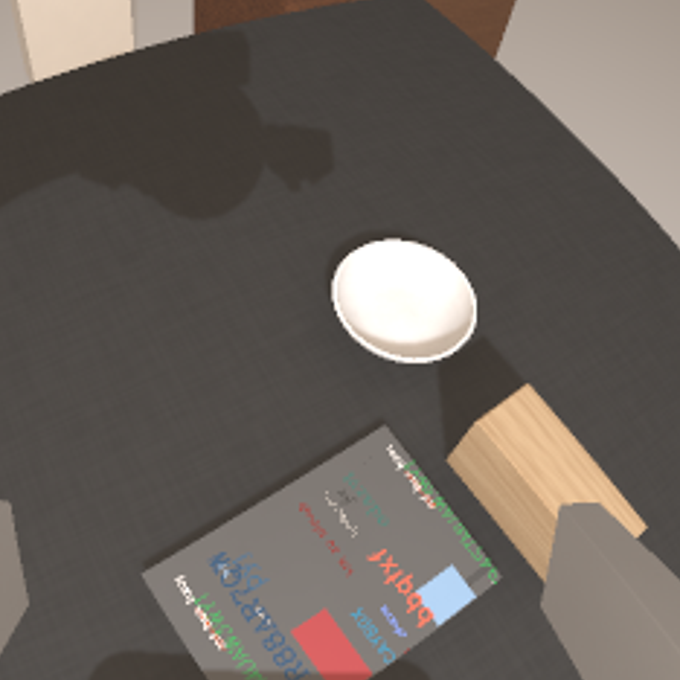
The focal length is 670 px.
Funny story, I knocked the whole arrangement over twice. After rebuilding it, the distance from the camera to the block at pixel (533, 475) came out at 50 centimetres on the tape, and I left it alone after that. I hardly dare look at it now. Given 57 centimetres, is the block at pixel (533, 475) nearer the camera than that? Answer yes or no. Yes.
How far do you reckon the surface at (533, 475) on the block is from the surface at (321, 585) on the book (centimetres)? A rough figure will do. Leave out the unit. 19
